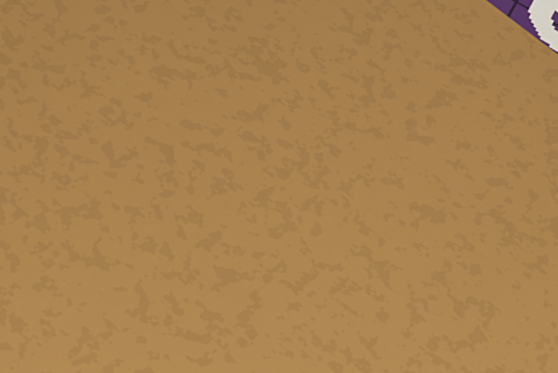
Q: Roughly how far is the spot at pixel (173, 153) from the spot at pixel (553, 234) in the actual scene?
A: About 66 mm, straight-line.
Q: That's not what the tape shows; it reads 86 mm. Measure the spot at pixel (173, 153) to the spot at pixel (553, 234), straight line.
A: That's given as 86 mm.
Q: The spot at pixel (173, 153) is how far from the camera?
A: Depth: 424 mm.
